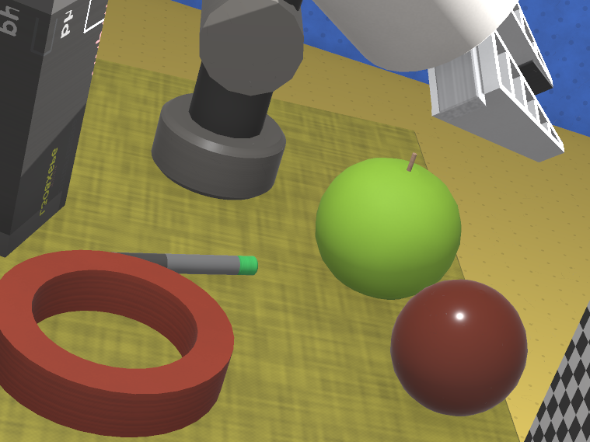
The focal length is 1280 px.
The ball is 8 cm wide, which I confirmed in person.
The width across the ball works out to 8 cm.
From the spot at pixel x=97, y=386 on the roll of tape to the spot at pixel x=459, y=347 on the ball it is 21 cm.
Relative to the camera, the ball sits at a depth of 73 cm.
